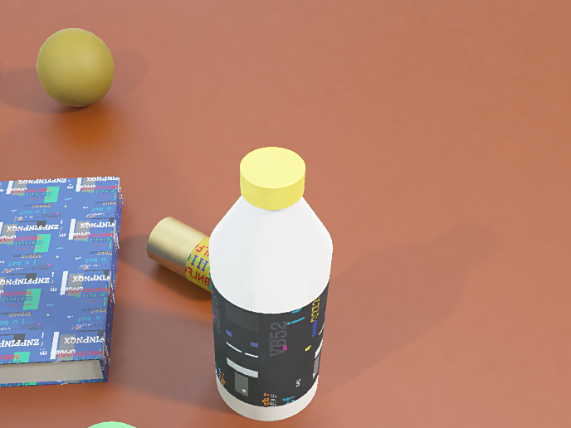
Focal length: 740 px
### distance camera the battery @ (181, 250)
49.3 centimetres

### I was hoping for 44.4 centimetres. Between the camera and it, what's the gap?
49.3 centimetres

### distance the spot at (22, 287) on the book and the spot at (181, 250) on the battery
10.6 centimetres

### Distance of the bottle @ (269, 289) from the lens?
35.4 centimetres

